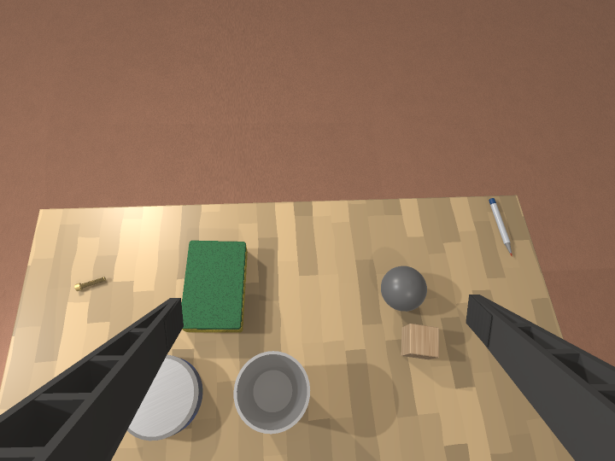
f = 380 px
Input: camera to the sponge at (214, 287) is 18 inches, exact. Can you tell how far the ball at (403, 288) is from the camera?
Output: ~17.8 inches
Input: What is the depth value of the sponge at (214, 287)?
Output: 18 inches
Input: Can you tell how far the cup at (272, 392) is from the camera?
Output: ~17.4 inches
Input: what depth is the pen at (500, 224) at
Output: ~21.6 inches
